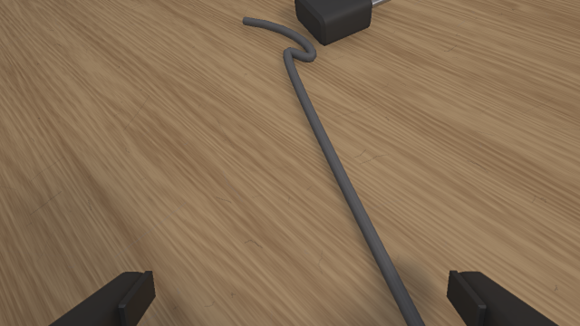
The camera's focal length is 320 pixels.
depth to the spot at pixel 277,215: 13.5 centimeters
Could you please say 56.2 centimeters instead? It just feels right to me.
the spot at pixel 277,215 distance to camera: 13.5 centimeters
